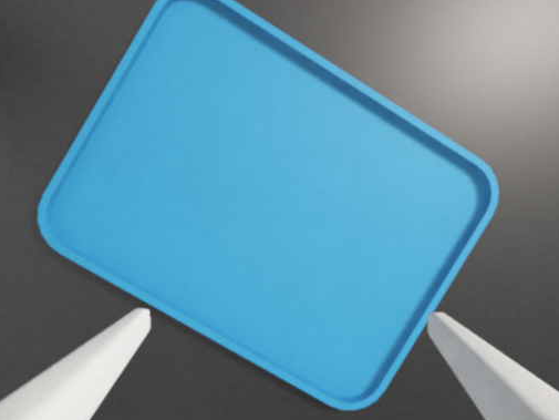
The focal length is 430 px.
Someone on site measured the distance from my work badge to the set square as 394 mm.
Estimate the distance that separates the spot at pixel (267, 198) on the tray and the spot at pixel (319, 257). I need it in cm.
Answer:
5.7
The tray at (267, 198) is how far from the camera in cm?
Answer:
30.7
